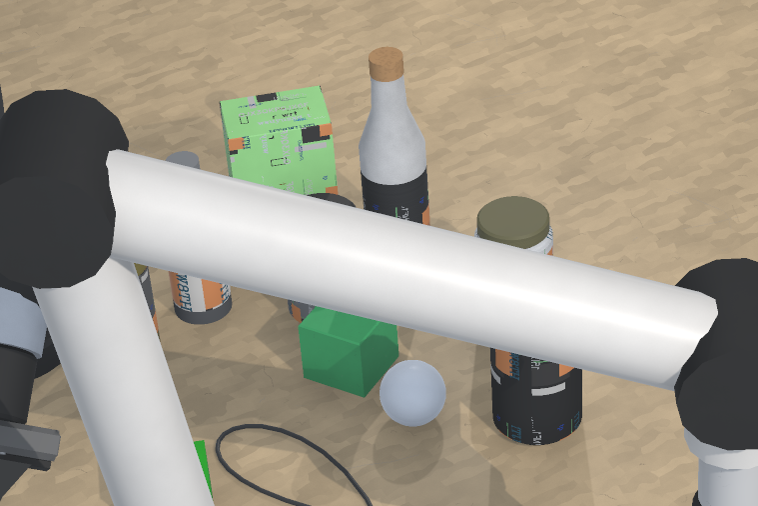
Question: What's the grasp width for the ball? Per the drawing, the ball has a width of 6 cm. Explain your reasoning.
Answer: Actual span ≈ 6.0 cm (your figure)
No estimate is needed, so the answer is 6.0 cm.
